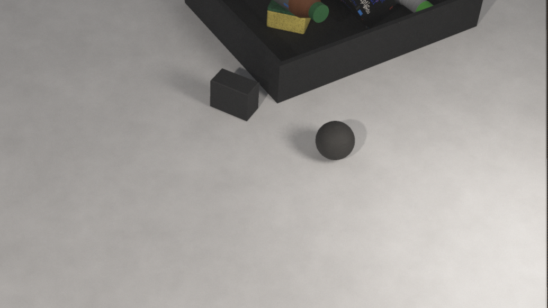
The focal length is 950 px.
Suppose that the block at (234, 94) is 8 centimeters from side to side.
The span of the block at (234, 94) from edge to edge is 8 centimeters.
